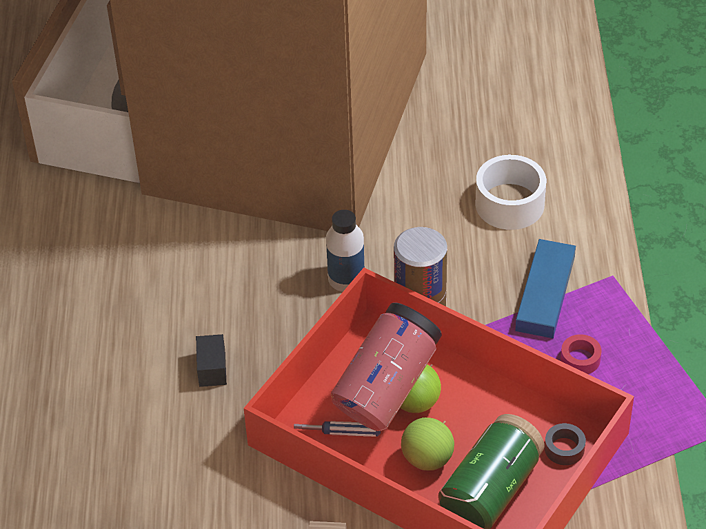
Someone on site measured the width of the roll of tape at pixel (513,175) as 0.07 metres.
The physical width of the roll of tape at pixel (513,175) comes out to 0.07 metres.
